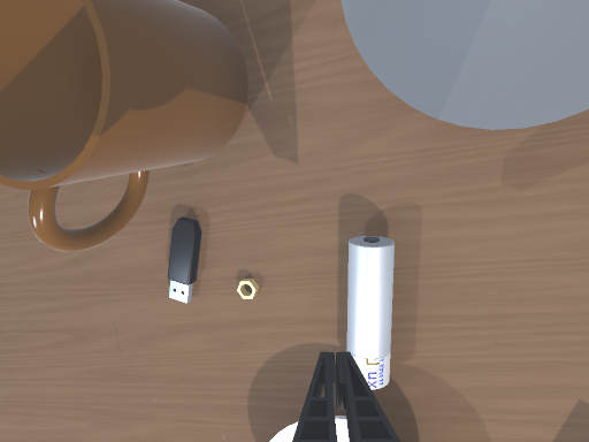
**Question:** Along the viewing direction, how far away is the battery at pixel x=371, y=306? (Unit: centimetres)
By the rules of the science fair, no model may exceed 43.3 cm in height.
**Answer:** Approximately 21.7 cm

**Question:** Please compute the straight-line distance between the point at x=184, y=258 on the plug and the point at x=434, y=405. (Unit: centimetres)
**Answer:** Approximately 14.9 cm

